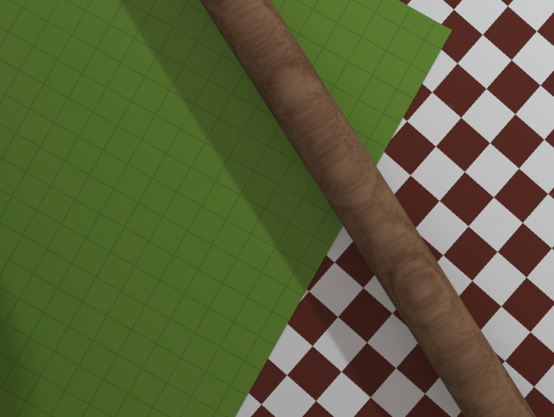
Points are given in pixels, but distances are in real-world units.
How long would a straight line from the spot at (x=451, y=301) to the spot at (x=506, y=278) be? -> about 0.035 m
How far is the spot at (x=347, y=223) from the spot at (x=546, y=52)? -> about 0.114 m
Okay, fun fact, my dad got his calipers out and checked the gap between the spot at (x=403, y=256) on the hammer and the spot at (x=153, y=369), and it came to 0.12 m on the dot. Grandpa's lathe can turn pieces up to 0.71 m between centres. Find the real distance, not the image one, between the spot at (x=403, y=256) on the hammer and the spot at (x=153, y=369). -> 0.12 m
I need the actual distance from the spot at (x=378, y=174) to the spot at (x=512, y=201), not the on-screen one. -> about 0.063 m
